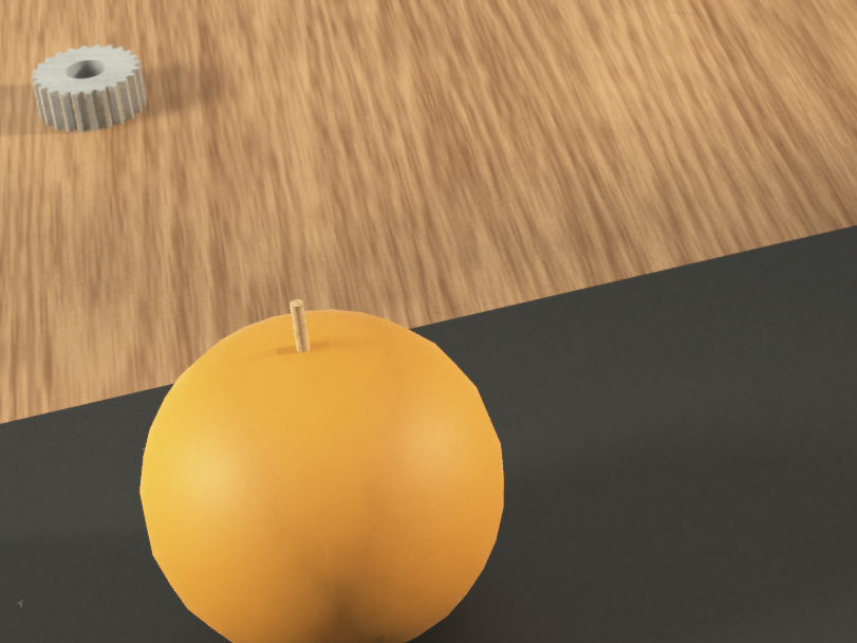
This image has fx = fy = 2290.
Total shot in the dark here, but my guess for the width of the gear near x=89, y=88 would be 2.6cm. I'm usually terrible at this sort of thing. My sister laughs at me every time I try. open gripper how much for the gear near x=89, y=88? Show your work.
Depth: about 63.7 cm
Opposite edges: (36, 98), (142, 78)
Apparent size = sqrt((142 - 36)^2 + (98 - 78)^2) = 108 px
Actual size = depth * apparent size / focal length = 63.7 * 108 / 2290 = 3.0 cm
